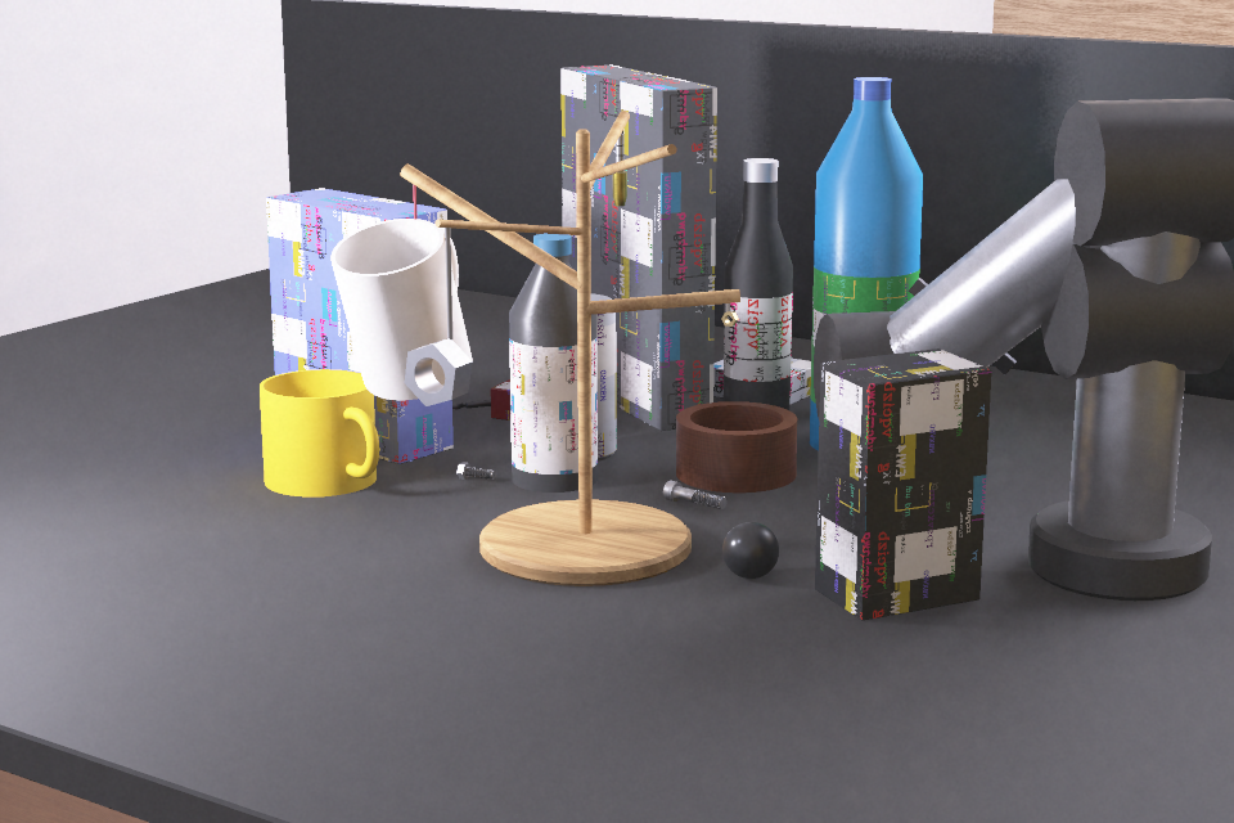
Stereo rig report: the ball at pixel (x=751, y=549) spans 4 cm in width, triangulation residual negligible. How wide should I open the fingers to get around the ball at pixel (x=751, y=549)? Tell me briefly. 4 cm
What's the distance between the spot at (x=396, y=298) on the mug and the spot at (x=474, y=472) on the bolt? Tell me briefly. Straight line: 26 cm.
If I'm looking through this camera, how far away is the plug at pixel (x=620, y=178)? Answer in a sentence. The depth is 158 cm.
